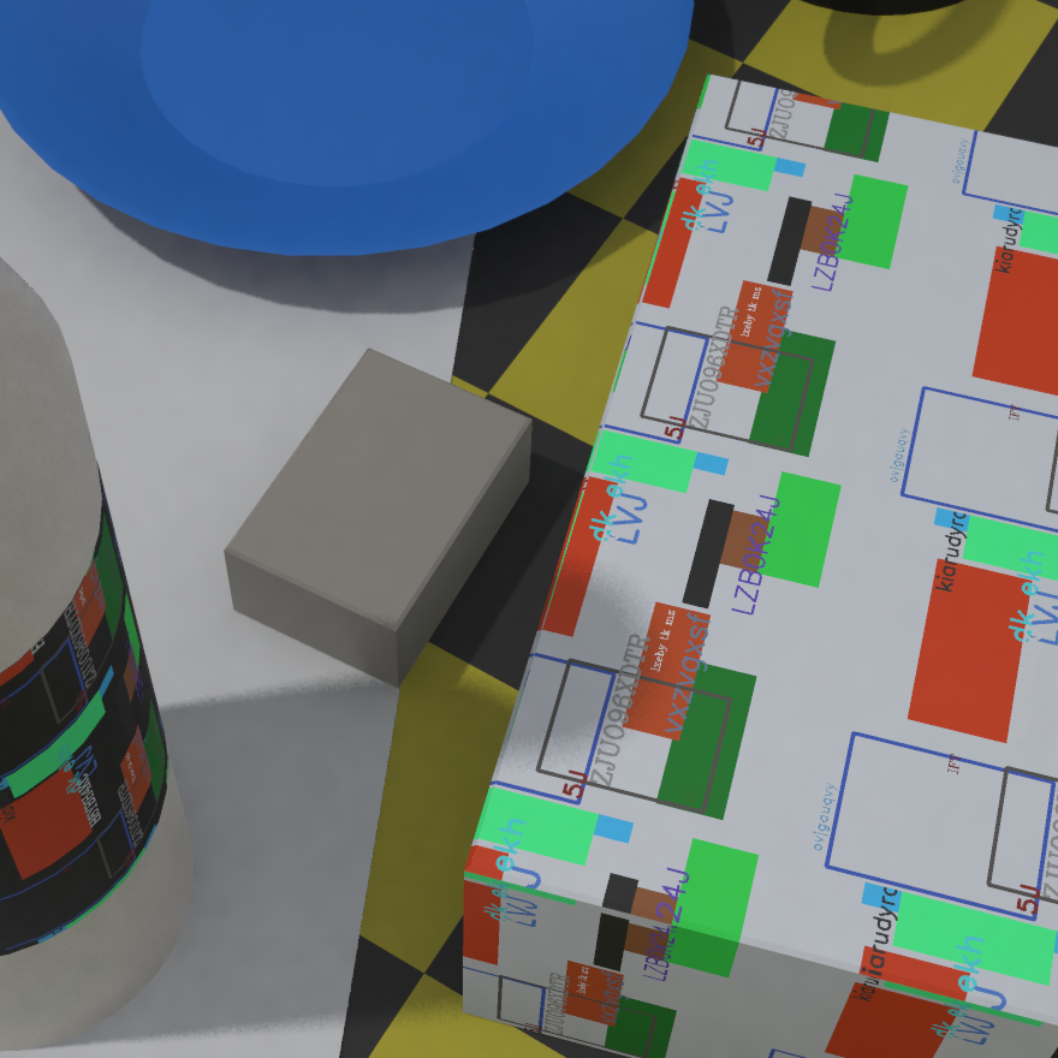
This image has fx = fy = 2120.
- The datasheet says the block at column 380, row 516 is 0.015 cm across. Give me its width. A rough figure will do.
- It looks closer to 4 cm, so I'd double-check that 0.015 cm.
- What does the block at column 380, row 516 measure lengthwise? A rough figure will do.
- Somewhere around 6 cm.
